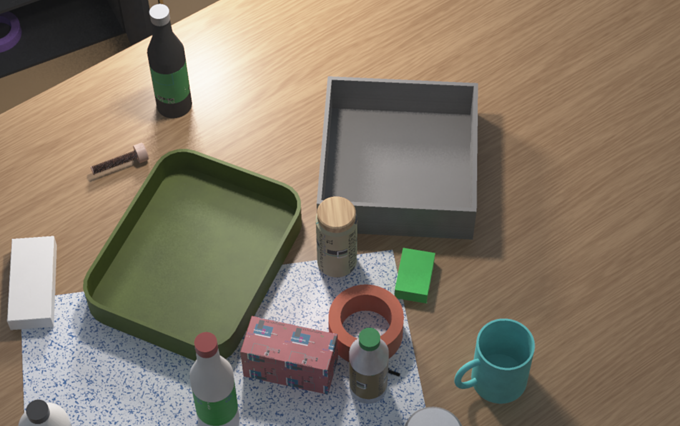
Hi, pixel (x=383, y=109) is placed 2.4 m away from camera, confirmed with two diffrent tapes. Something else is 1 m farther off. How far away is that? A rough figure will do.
3.4 m

